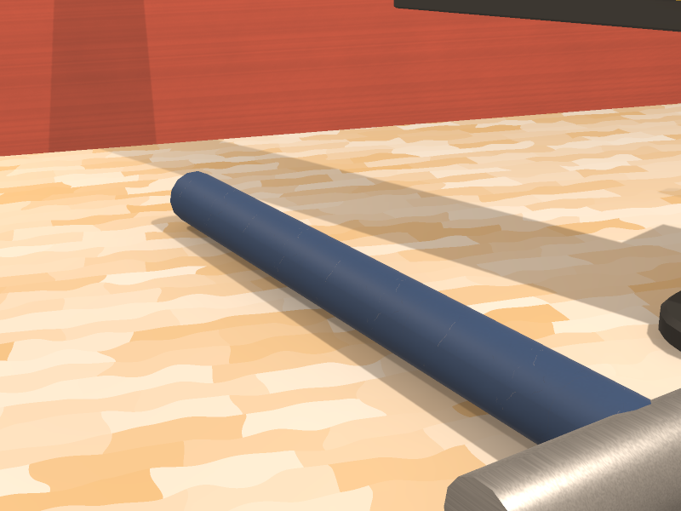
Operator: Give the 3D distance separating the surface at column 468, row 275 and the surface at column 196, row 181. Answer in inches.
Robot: ~5.3 inches
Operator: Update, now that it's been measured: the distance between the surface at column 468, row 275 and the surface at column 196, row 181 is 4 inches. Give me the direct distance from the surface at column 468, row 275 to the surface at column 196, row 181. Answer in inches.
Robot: 4 inches
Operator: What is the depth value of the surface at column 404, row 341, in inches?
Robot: ~8.9 inches
